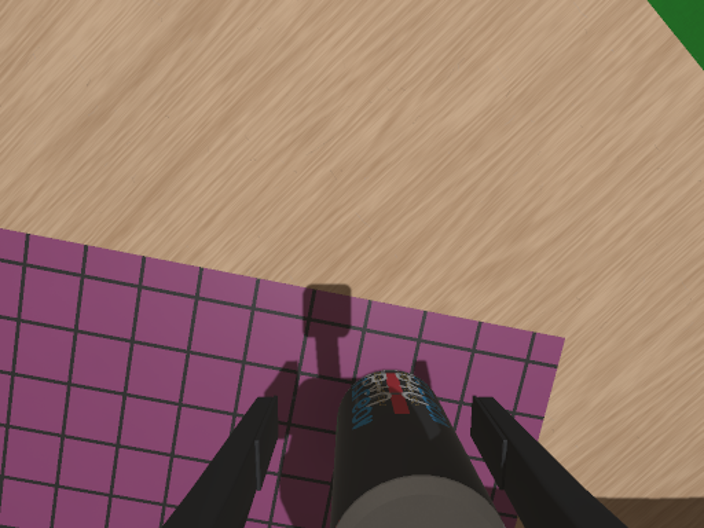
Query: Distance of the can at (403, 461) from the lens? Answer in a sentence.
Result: The depth is 142 millimeters.
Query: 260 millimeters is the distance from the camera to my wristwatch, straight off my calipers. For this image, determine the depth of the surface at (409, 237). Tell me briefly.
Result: About 229 millimeters.
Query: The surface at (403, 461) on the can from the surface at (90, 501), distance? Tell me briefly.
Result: Straight line: 253 millimeters.
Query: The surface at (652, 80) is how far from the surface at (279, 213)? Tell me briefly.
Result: Somewhere around 259 millimeters.
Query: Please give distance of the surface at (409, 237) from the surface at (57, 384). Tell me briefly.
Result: Somewhere around 266 millimeters.
